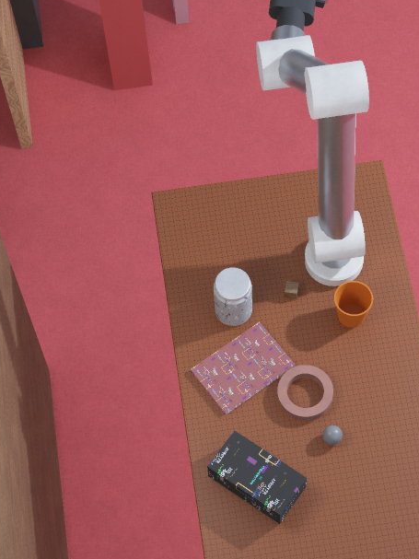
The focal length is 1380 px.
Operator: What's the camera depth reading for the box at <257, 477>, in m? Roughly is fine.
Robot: 2.7m
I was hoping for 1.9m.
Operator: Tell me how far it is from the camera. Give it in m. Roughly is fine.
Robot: 2.7m
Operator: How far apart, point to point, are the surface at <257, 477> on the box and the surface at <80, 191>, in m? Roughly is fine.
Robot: 1.6m
